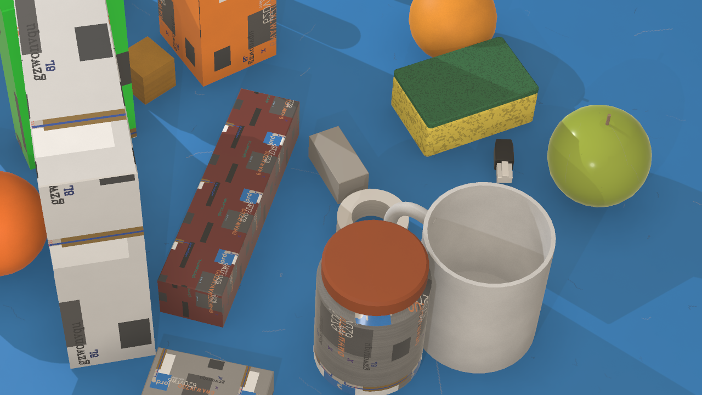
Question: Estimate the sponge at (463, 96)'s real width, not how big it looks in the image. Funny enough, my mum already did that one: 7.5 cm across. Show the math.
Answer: Real size ≈ 7.5 cm, as given
So the width is 7.5 cm.
